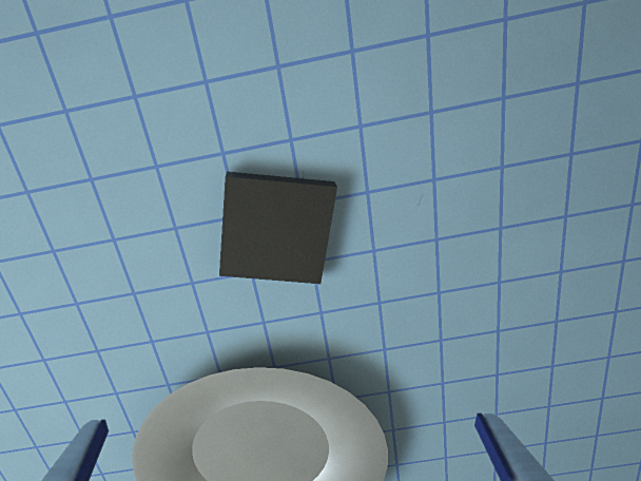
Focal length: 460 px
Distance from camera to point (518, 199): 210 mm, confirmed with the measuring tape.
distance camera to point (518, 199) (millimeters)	210
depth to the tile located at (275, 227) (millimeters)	193
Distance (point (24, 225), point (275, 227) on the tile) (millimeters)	110
